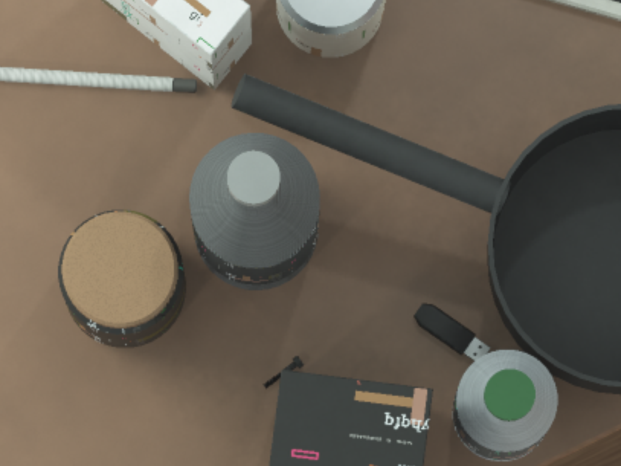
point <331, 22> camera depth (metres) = 3.91
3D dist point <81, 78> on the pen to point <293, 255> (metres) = 0.22
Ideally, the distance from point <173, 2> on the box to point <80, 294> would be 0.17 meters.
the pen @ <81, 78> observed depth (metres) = 4.02
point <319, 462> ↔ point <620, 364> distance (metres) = 0.25
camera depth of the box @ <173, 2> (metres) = 3.85
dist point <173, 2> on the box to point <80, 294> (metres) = 0.18
